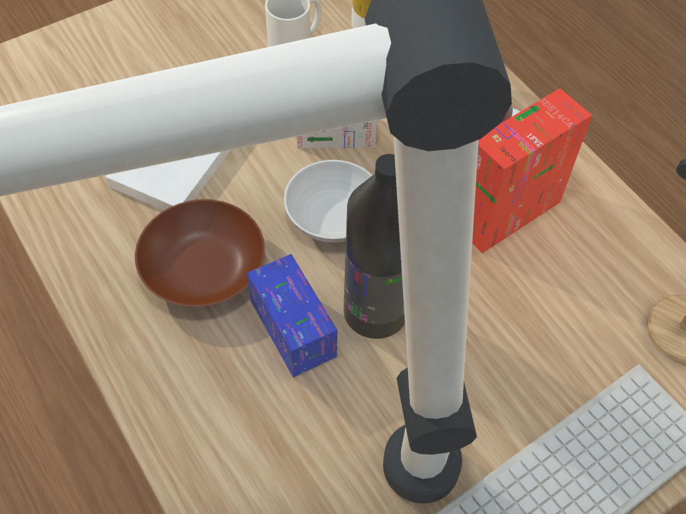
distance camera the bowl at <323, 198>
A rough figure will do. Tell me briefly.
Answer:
Maybe 131 cm.
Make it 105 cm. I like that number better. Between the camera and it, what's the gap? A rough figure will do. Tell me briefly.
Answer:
Roughly 131 cm from the viewpoint.
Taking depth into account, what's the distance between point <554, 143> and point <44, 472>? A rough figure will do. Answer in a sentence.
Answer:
My estimate is 142 cm.
